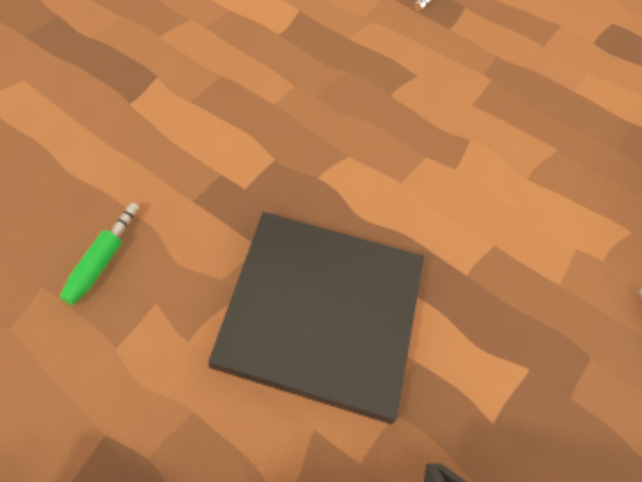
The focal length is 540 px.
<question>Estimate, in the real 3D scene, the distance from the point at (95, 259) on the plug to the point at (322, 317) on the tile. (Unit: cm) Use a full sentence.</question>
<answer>Going straight from the point at (95, 259) on the plug to the point at (322, 317) on the tile covers 6.9 cm.</answer>
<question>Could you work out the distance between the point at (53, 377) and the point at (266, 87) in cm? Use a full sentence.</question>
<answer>A string stretched from the point at (53, 377) to the point at (266, 87) would measure 13.1 cm.</answer>
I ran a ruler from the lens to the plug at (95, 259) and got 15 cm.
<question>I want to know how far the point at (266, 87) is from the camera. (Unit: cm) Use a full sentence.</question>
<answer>The depth at the point at (266, 87) is 20.5 cm.</answer>
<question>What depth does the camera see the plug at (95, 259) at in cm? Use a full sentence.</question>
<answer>The depth at the plug at (95, 259) is 15 cm.</answer>
